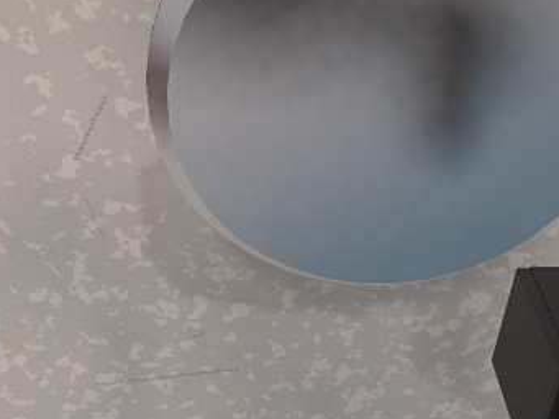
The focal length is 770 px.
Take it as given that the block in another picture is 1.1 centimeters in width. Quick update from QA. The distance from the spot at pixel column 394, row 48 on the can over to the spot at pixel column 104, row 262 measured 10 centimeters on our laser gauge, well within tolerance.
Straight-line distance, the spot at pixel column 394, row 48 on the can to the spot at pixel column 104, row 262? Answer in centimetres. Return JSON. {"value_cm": 10}
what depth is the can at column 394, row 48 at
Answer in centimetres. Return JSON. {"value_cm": 11.9}
